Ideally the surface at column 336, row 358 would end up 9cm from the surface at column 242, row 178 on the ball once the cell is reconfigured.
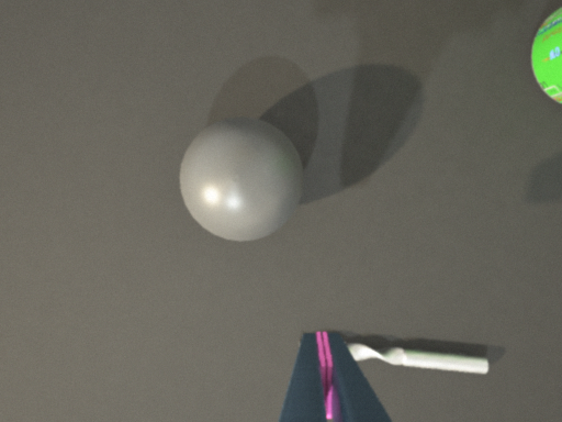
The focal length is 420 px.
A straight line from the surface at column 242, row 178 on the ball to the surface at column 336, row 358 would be 8cm long.
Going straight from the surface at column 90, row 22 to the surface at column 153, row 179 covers 9cm.
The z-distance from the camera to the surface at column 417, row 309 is 23cm.
